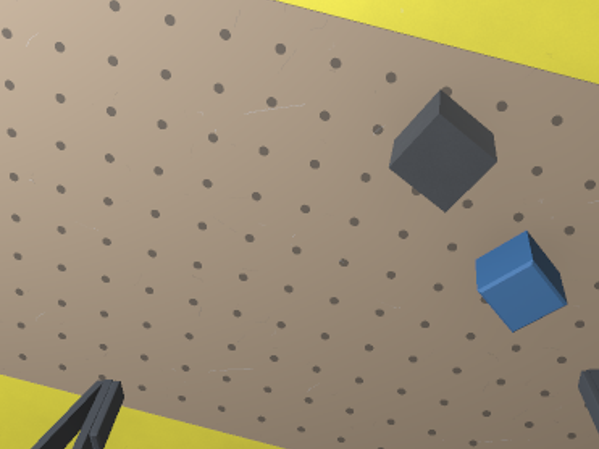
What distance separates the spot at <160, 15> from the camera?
Roughly 267mm.
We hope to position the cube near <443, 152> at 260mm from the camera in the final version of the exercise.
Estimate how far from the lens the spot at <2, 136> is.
Roughly 311mm.
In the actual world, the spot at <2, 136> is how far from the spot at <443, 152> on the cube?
Roughly 202mm.
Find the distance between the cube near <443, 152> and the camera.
Roughly 239mm.
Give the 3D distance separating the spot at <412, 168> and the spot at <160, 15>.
Roughly 118mm.
